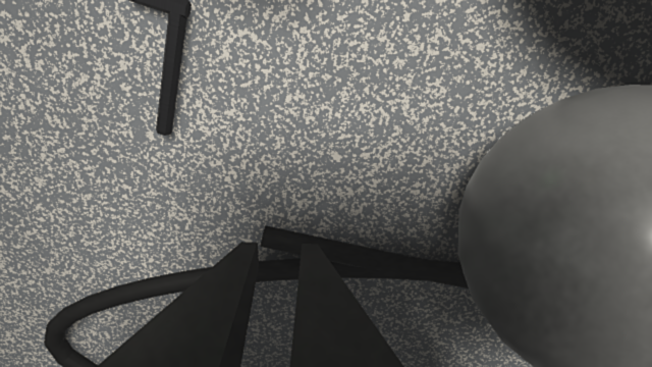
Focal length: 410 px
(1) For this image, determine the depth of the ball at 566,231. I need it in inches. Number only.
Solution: 2.7
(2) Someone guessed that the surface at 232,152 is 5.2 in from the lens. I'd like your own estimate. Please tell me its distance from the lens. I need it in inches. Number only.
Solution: 4.8
